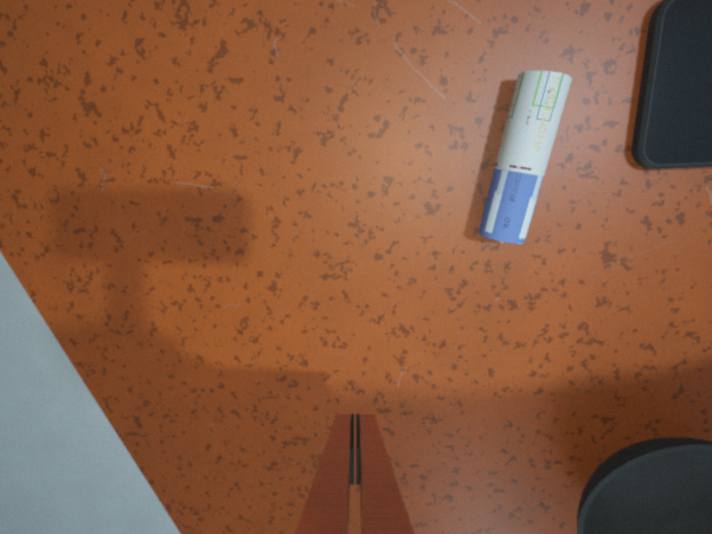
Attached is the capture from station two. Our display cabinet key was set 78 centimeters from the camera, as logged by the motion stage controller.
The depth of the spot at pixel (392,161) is 19.2 centimeters.
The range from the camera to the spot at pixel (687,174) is 18.1 centimeters.
